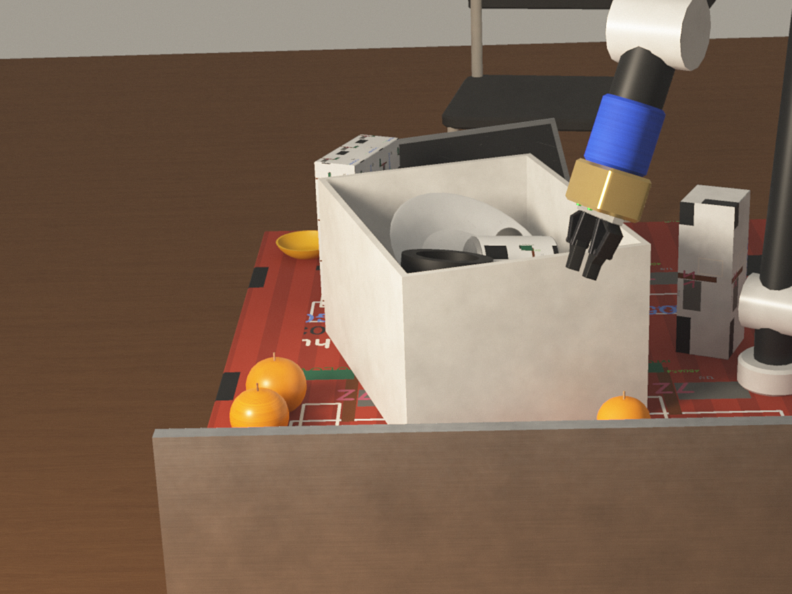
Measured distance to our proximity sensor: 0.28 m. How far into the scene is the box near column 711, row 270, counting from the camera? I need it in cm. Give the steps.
True span: about 22.0 cm
Opposite edges: (708, 356), (715, 187)
Span in the image = sqrt((715 - 708)^2 + (356 - 187)^2) = 169 px
Focal length: about 1680 px
Distance = focal length * true span / span in the image = 1680 * 22.0 / 169 = 218.7 cm
